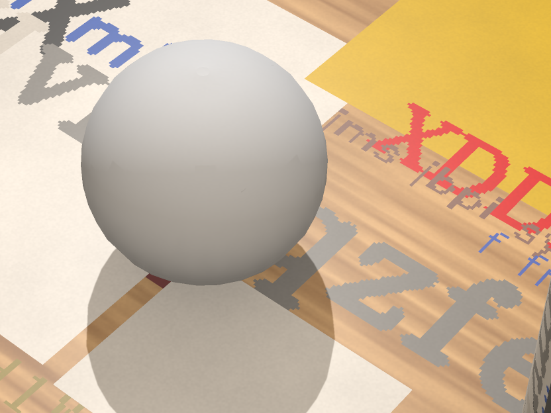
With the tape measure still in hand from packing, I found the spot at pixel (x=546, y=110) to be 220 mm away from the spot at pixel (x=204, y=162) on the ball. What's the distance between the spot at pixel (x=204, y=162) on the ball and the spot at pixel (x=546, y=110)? 220 mm
